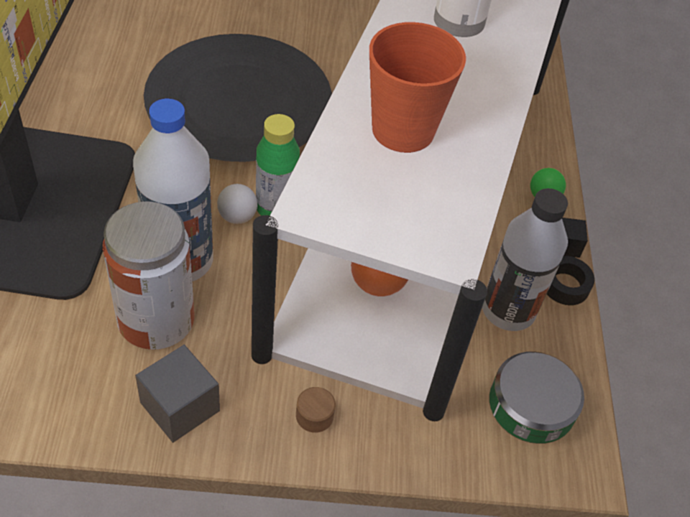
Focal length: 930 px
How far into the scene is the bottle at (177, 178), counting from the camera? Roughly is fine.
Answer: 0.84 m
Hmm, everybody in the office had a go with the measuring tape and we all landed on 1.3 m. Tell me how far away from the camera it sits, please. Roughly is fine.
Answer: 1.3 m
